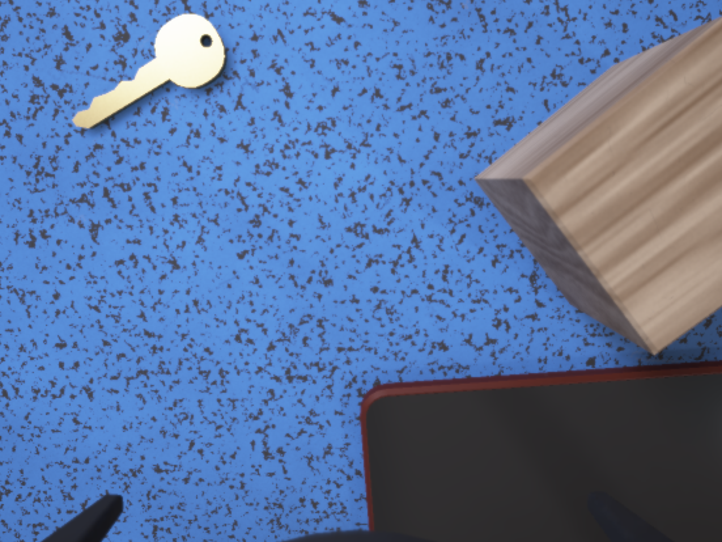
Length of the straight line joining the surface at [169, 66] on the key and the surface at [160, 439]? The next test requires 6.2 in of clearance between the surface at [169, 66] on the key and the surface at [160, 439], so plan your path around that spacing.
5 in
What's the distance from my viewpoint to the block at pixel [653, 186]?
4.6 in
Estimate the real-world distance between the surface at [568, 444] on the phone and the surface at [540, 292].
2.1 in
